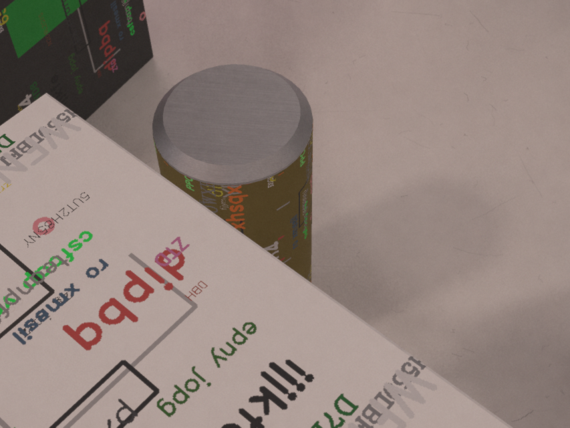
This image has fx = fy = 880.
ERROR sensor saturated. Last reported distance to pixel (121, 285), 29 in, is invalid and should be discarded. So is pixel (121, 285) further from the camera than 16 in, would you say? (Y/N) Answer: N
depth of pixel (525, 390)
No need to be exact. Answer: 15 in
